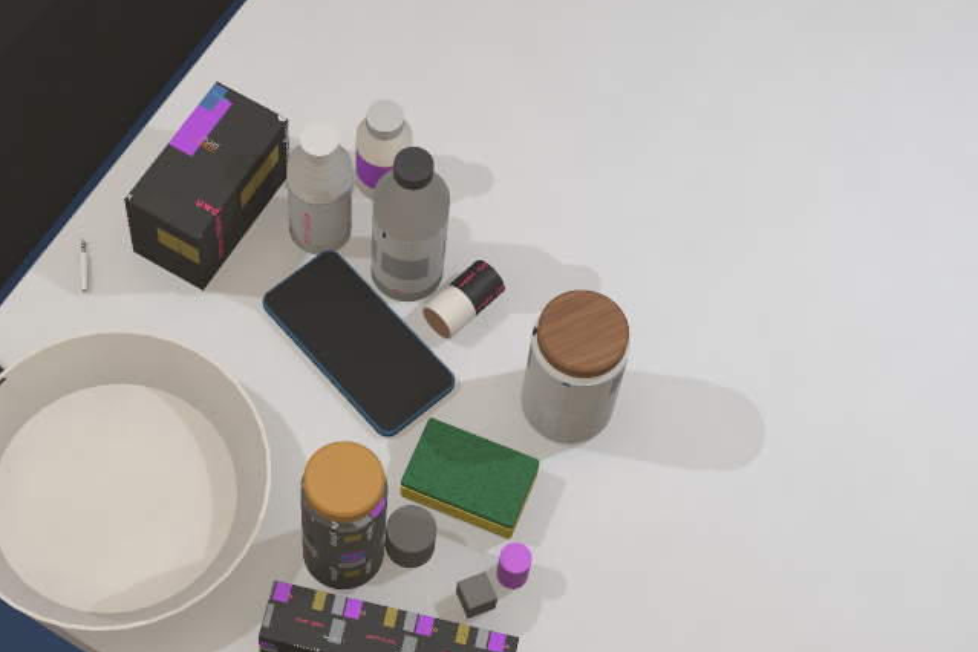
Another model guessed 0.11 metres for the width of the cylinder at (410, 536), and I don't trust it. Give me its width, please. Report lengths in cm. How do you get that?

Depth ≈ 152.1 cm
Edges: (386, 536), (435, 536)
Size in pixels = 435 - 386 = 49 px
Focal length ≈ 2060 px
Real size = depth * size in pixels / focal length = 152.1 * 49 / 2060 = 3.6 cm
